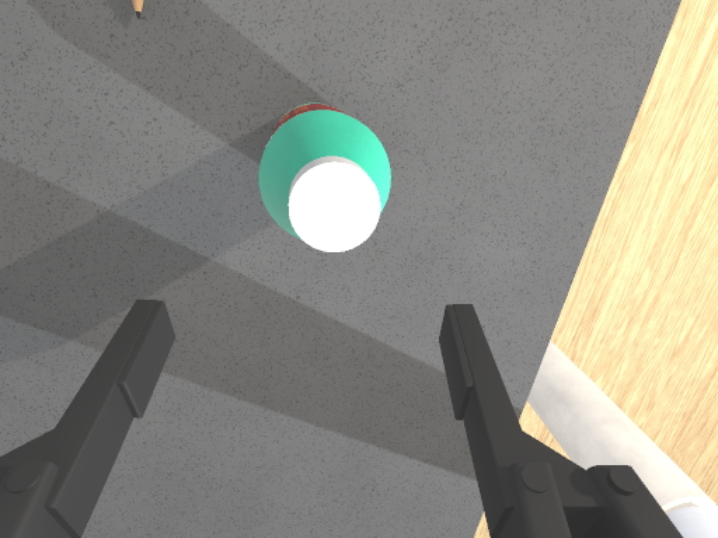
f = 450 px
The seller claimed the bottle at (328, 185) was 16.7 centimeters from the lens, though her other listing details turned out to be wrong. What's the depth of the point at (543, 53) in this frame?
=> approx. 28 centimeters
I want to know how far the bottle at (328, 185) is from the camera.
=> approx. 14.2 centimeters
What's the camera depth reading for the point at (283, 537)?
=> approx. 40.9 centimeters
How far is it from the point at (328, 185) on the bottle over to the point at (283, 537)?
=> approx. 38.6 centimeters
